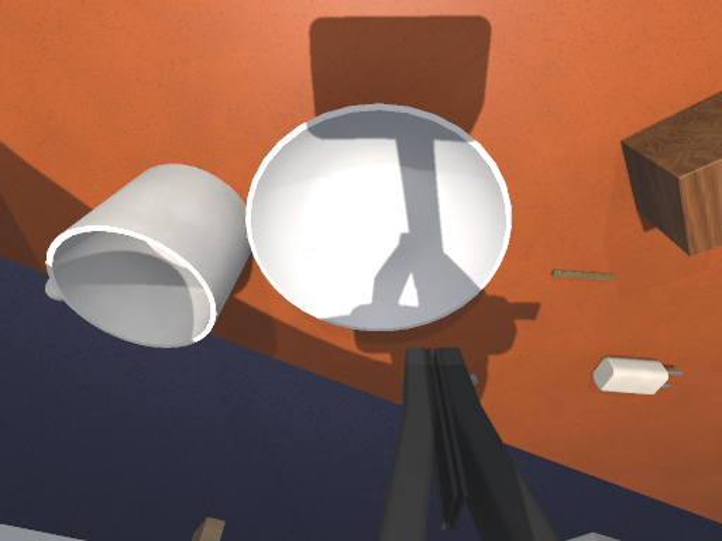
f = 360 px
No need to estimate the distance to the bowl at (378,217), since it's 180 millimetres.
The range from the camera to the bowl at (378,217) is 180 millimetres.
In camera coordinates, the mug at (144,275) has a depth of 188 millimetres.
